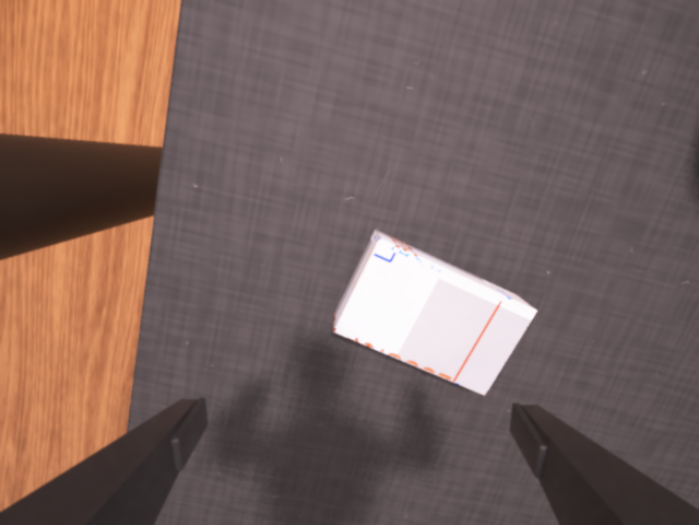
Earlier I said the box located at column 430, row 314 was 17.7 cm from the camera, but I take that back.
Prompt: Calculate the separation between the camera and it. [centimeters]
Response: That's 20.4 cm.

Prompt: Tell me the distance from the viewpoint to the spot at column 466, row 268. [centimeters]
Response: Estimated at 22.7 cm.

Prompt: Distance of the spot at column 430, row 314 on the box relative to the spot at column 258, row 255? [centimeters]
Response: Close to 10.2 cm.

